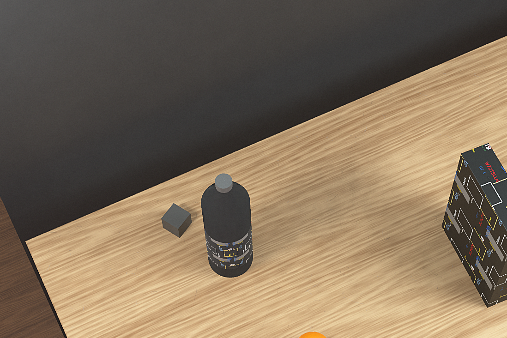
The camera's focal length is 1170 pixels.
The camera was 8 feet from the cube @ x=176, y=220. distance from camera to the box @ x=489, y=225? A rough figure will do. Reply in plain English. It's 7 feet away.
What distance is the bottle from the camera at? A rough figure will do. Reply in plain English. That's 7 feet.
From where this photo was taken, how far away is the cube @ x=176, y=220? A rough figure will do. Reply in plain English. It's 8 feet away.
